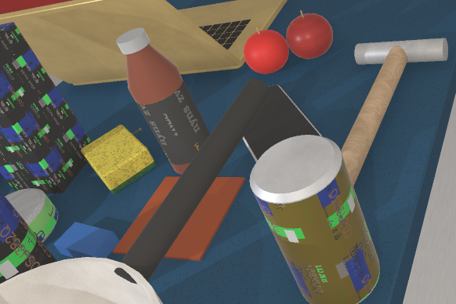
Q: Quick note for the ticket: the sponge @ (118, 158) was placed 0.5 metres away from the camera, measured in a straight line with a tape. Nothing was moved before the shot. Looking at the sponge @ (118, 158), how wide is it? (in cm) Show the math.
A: Distance from the camera = 50.0 cm (from the question)
Edge pixels: (96, 172), (140, 142)
Size in the image = sqrt((140 - 96)^2 + (172 - 142)^2) = 53 px
Focal length ≈ 540 px
Actual size = distance from the camera * size in the image / focal length = 50.0 * 53 / 540 = 4.9 cm
